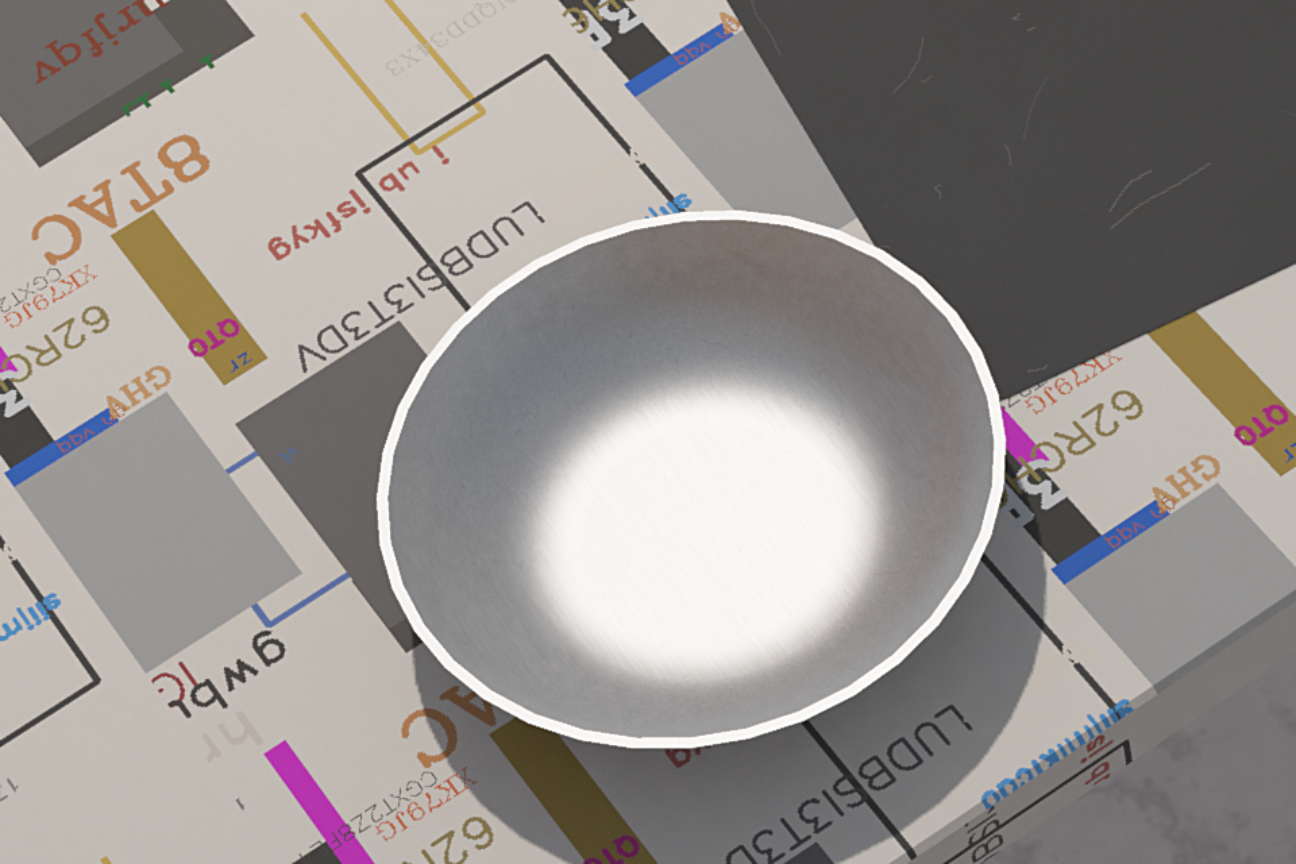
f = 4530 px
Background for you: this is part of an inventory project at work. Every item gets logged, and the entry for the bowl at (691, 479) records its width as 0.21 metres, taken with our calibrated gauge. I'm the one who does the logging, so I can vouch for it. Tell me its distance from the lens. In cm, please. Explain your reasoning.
Actual size ~ 21.0 cm (as stated)
Opposite edges: (390, 577), (993, 382)
Size in pixels = sqrt((993 - 390)**2 + (577 - 382)**2) = 634 px
Distance from the camera = focal length * actual size / size in pixels = 4530 * 21.0 / 634 = 150.0 cm
